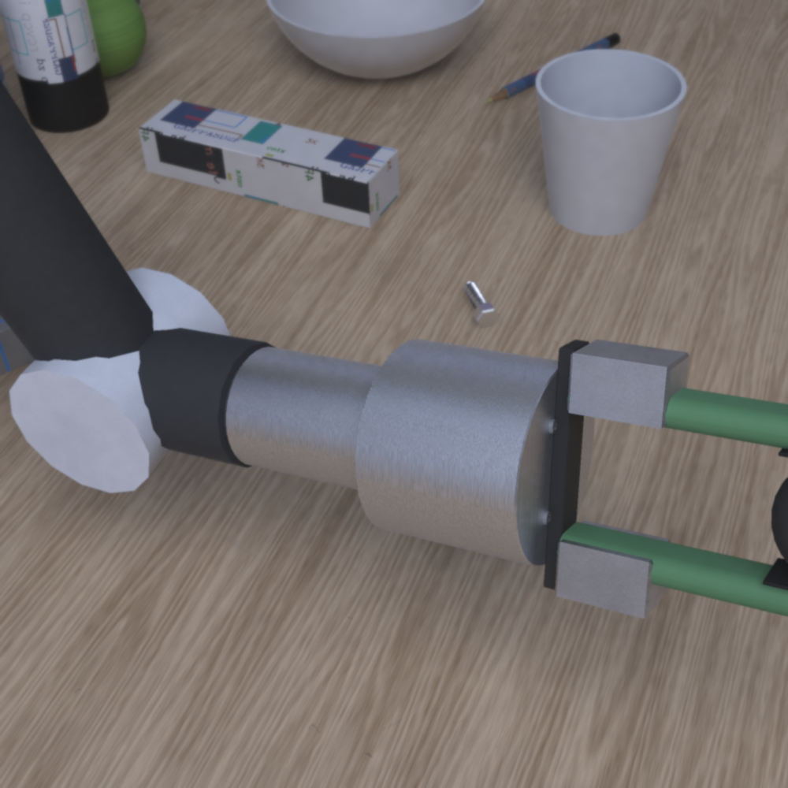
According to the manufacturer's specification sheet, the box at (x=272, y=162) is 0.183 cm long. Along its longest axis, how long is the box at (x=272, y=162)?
I think there's been a mix-up: it looks like 0.183 metres, not 0.183 cm.

